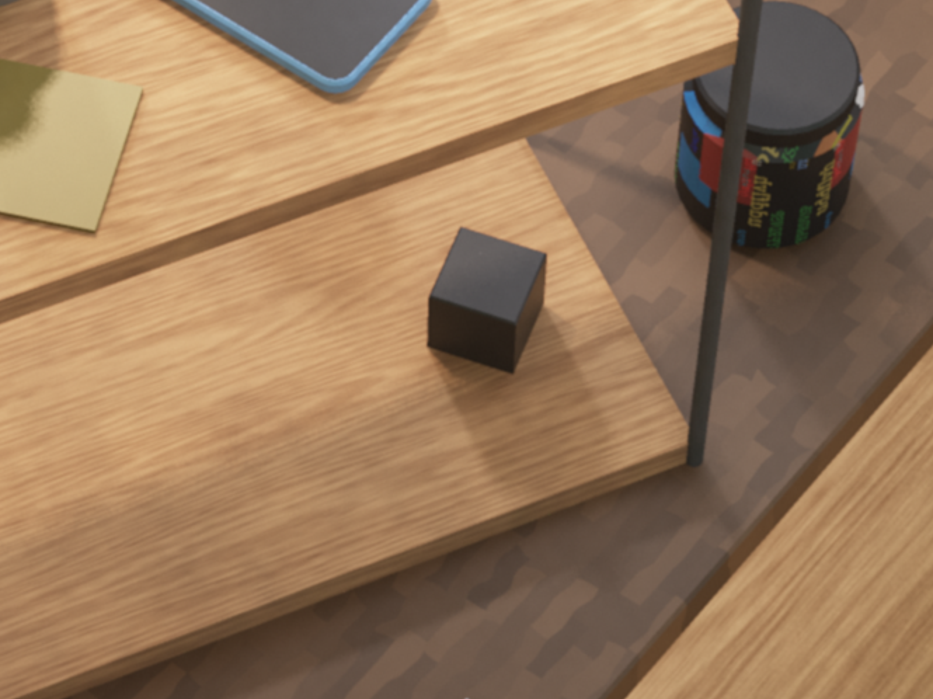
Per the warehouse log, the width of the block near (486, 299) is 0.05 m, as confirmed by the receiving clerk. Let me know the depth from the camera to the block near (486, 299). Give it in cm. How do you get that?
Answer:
Real span ≈ 5.0 cm (your figure)
Opposite edges: (435, 283), (538, 316)
Span in pixels = √((538 - 435)² + (316 - 283)²) = 108 px
Focal length ≈ 4370 px
Distance = focal length × real span / span in pixels = 4370 × 5.0 / 108 = 202.3 cm
